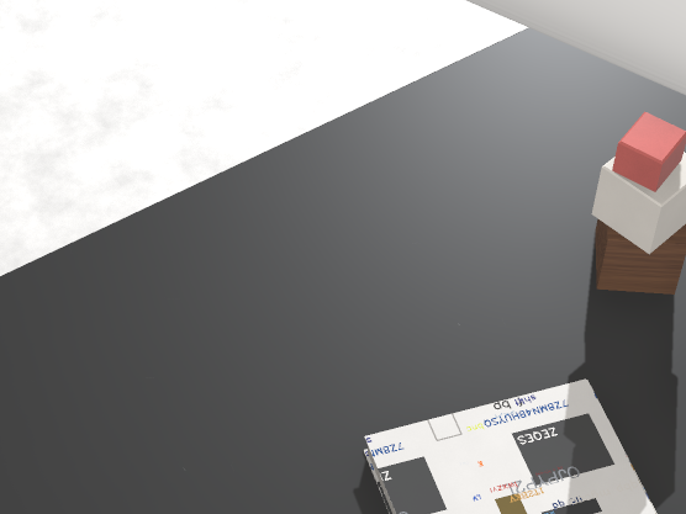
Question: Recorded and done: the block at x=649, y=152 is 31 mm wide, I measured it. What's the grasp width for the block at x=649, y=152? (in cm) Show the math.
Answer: Actual size ≈ 3.1 cm (as stated)
So the width is 3.1 cm.
